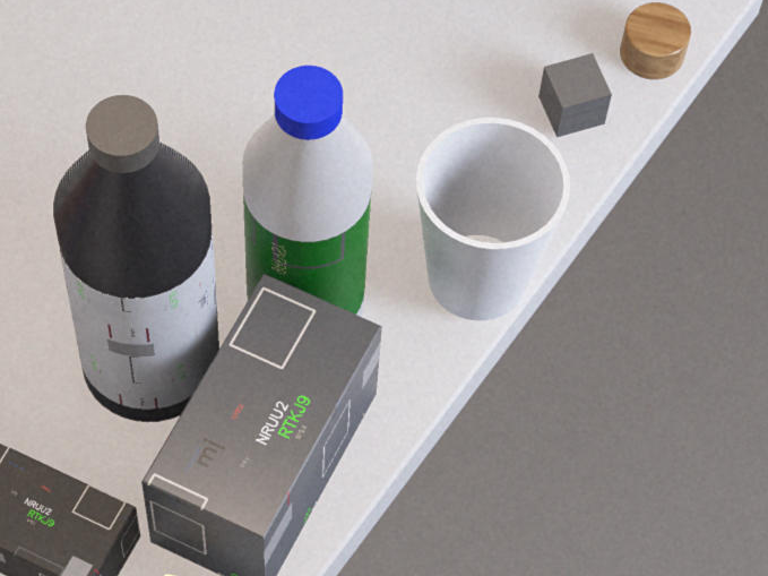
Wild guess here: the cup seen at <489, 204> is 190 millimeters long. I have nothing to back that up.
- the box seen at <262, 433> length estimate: 138 millimeters
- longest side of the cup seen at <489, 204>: 100 millimeters
